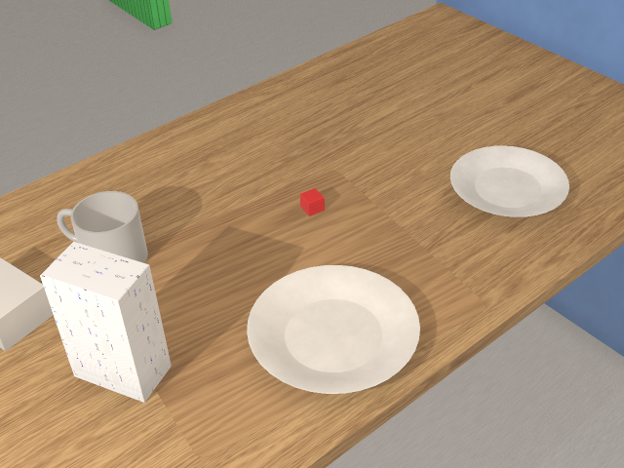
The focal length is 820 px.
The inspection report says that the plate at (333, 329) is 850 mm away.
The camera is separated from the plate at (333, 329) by 850 mm.
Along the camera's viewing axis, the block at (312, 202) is 980 mm out.
